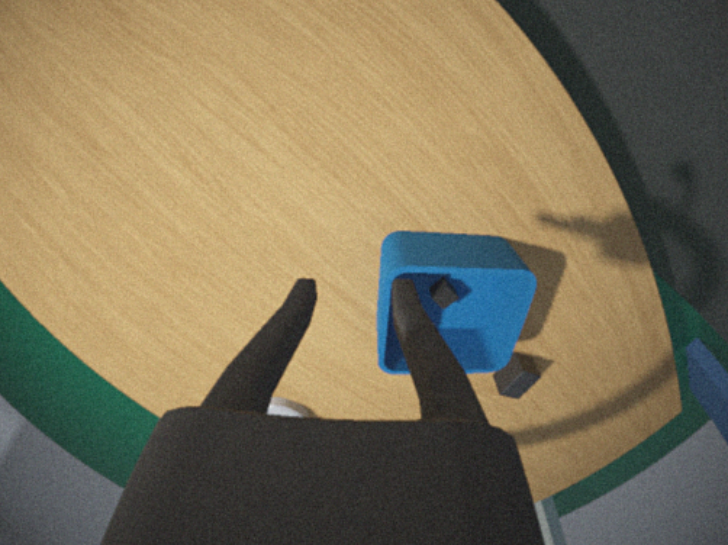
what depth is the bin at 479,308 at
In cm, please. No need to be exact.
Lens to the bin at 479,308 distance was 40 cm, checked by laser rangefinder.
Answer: 40 cm
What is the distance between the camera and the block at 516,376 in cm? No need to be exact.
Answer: roughly 42 cm
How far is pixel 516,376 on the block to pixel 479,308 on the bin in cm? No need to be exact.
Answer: roughly 12 cm
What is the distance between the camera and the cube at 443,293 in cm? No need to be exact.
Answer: roughly 36 cm
